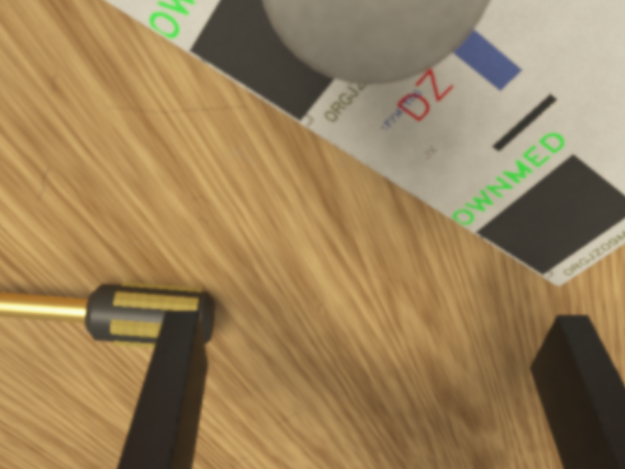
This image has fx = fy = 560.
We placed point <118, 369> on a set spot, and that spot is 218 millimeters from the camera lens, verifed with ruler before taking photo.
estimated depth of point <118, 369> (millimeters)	218
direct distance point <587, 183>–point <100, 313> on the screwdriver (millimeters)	143
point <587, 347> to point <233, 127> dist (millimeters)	96
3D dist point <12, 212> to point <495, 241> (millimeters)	140
